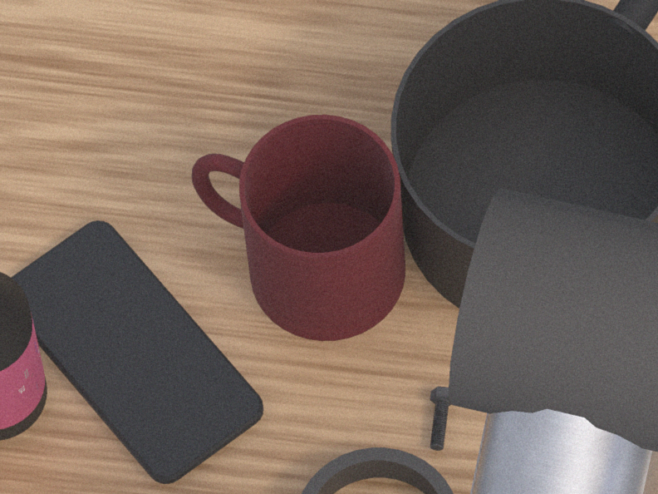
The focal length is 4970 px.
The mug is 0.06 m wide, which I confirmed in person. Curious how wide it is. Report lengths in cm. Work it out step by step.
True span = 6.0 cm, as given
So the width is 6.0 cm.
